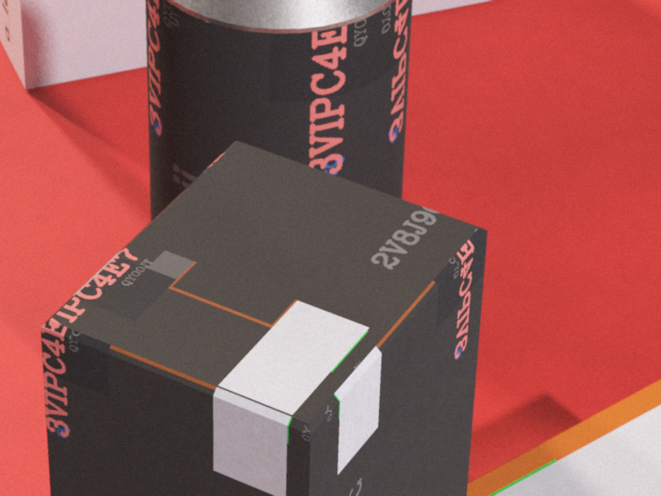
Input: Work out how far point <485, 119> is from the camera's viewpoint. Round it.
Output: 27 inches
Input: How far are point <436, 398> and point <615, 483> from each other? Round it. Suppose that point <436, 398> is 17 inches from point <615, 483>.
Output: 17 inches
